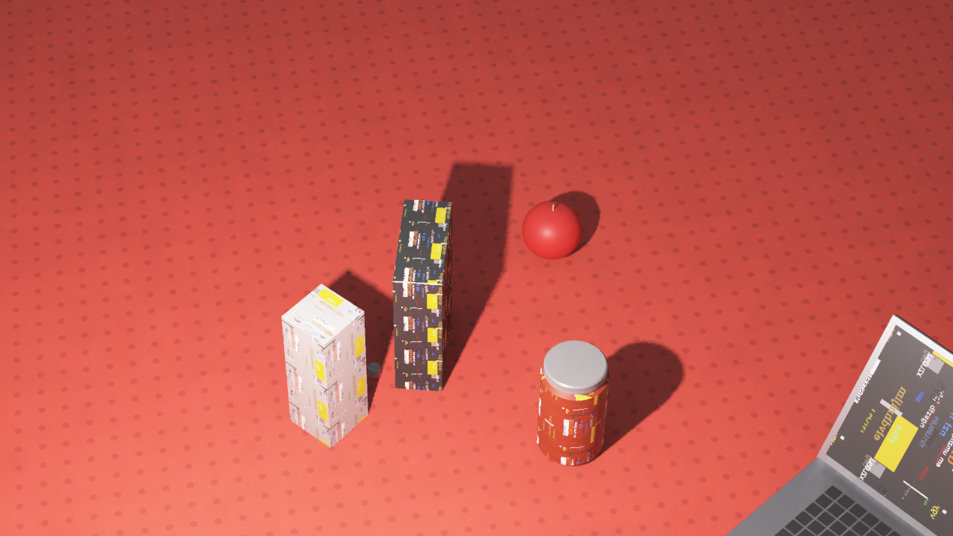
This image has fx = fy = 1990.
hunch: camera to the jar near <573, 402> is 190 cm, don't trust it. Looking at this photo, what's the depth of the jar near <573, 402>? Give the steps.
Physical size ~ 8.2 cm
Opposite edges: (539, 400), (606, 405)
Apparent size = sqrt((606 - 539)**2 + (405 - 400)**2) = 67 px
Distance from the camera = focal length * physical size / apparent size = 1990 * 8.2 / 67 = 243.6 cm
